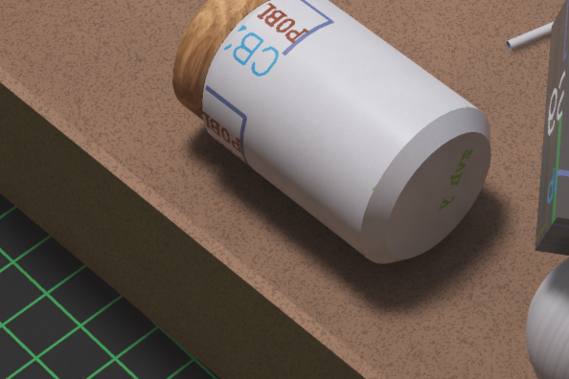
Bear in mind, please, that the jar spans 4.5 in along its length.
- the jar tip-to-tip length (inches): 4.5
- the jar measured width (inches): 2.4
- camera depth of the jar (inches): 33.2
